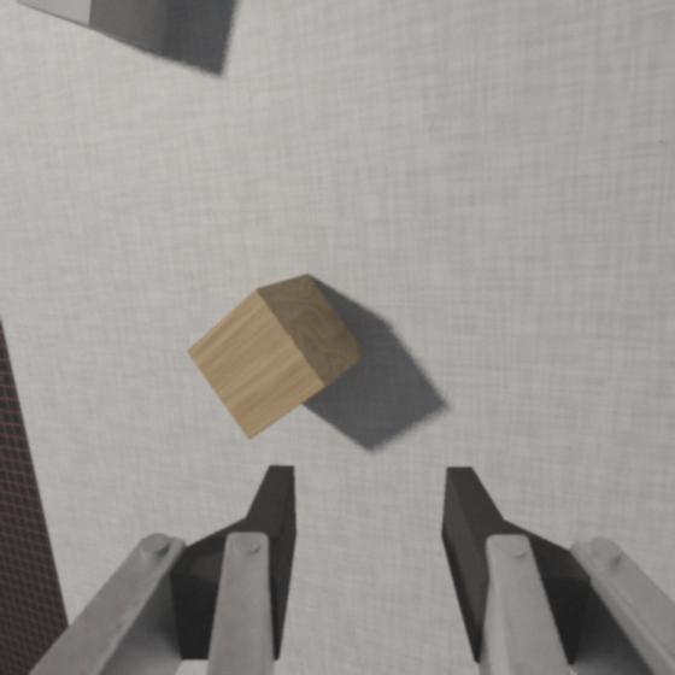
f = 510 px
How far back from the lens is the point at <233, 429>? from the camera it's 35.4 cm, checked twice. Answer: 35.4 cm.
